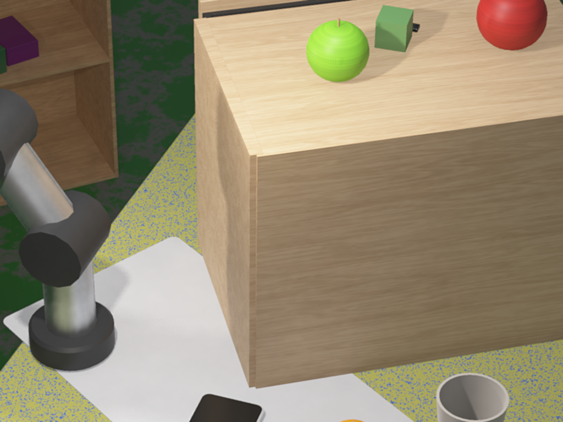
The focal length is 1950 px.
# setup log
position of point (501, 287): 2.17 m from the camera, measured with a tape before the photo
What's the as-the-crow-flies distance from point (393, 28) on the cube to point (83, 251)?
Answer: About 0.41 m
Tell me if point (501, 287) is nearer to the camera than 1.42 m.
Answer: No
